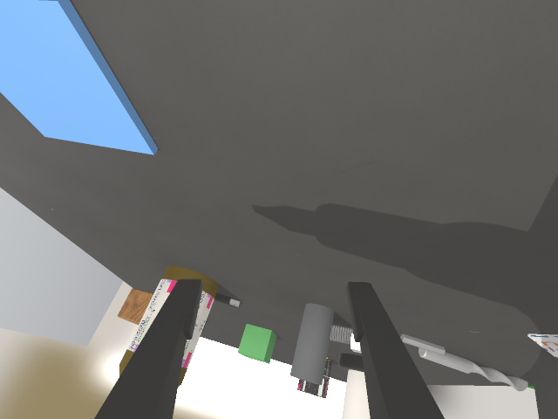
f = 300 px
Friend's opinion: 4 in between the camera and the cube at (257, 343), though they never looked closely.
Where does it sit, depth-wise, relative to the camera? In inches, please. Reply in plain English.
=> The range from the camera to the cube at (257, 343) is 19 in.
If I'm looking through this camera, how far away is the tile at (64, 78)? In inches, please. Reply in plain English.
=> The scene depth at the tile at (64, 78) is 4 in.
